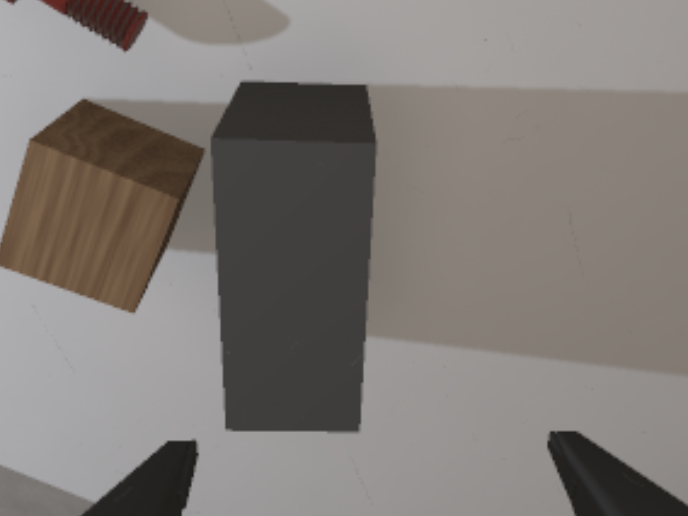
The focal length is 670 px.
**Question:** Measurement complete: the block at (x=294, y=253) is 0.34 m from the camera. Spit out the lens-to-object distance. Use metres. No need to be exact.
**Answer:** 0.34

